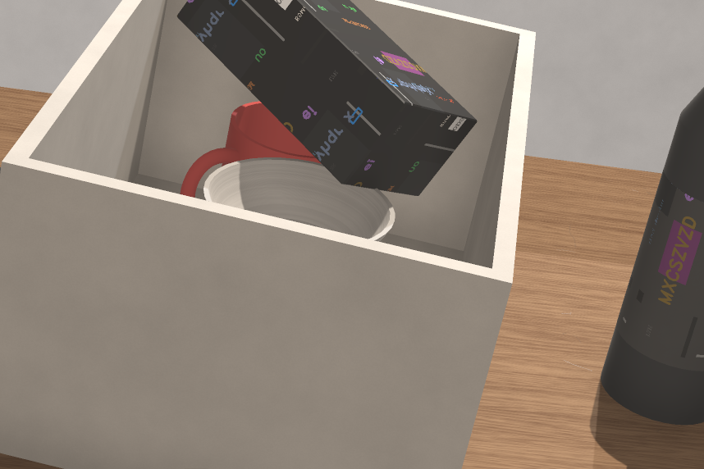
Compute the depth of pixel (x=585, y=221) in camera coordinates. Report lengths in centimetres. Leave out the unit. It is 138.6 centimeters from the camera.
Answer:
138.6
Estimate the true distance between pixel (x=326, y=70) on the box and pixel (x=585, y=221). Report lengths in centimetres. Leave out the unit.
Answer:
37
